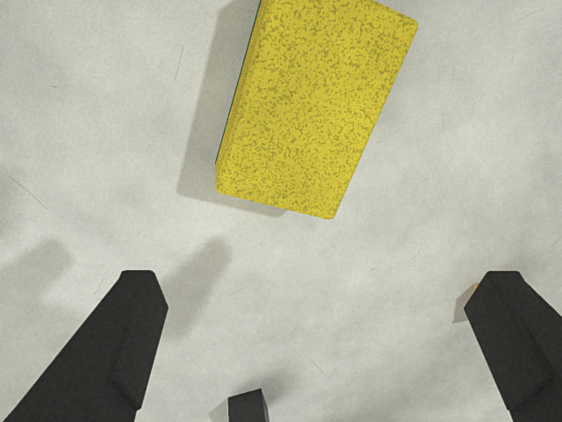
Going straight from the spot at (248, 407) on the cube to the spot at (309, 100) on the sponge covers 9.5 inches.
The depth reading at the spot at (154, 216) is 8.1 inches.
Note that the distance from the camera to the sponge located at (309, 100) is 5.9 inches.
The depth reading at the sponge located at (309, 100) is 5.9 inches.
